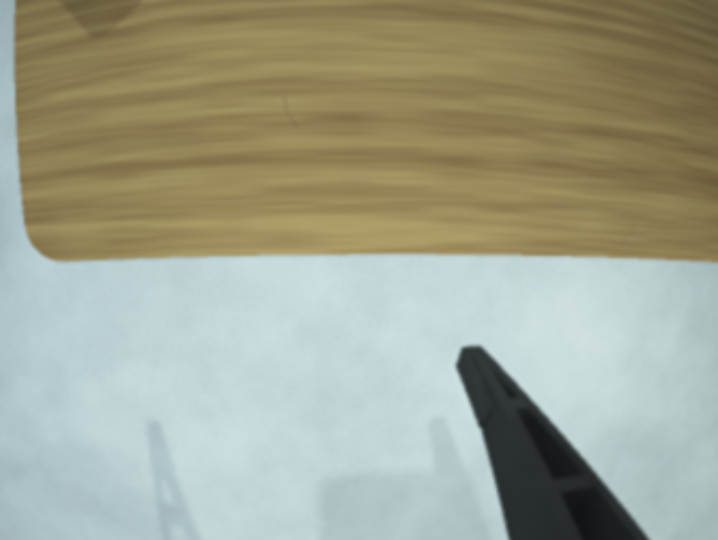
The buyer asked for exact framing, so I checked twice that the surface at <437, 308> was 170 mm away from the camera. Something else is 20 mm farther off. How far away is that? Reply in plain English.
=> That comes to 190 mm.
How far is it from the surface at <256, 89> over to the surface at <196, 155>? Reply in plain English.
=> Measured point to point, the surface at <256, 89> and the surface at <196, 155> are 29 mm apart.
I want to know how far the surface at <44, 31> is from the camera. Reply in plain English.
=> The surface at <44, 31> has a depth from the camera of 132 mm.
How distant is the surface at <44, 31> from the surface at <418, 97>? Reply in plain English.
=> Measured in 3D, the distance from the surface at <418, 97> to the surface at <44, 31> is 132 mm.
